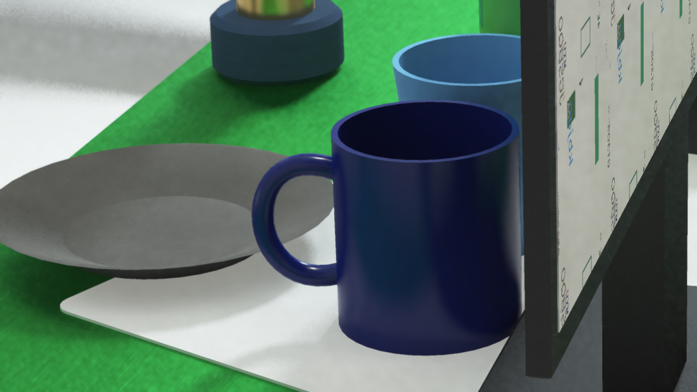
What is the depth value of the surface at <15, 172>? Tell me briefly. 3.508 meters.
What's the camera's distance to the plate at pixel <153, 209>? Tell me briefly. The plate at pixel <153, 209> sits about 1.348 meters away.
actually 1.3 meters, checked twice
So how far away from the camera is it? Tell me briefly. 1.3 meters.
